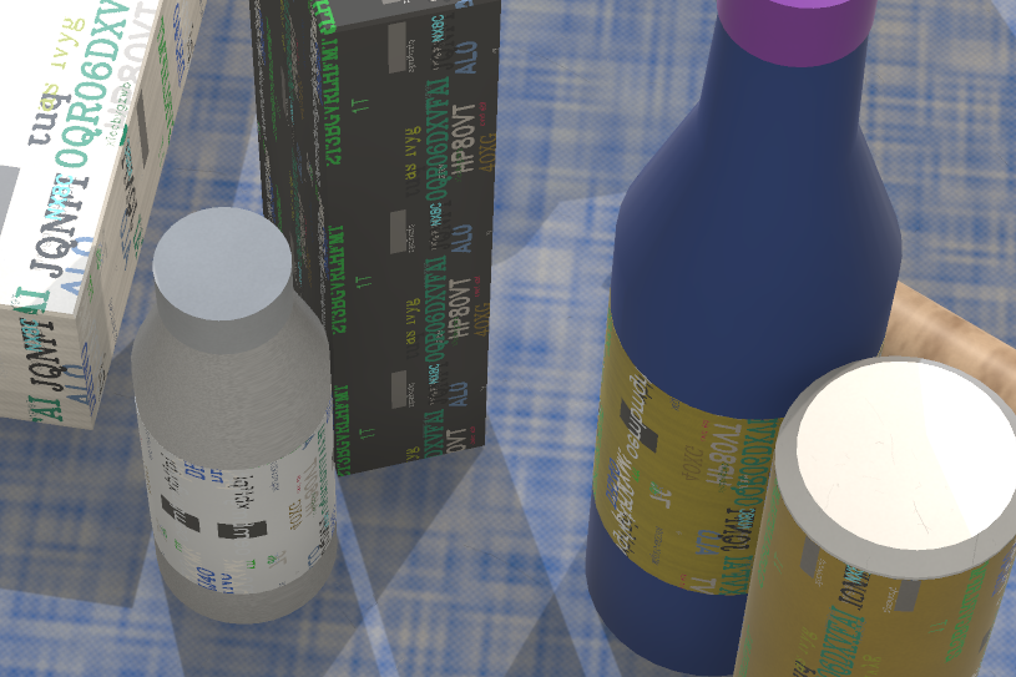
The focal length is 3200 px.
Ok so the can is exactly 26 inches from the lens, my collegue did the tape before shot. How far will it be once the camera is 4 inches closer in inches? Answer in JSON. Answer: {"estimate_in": 22}
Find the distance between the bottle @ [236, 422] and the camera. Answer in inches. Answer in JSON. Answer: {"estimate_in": 28.4}
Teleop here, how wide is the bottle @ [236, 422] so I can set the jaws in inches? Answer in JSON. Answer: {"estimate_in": 1.8}
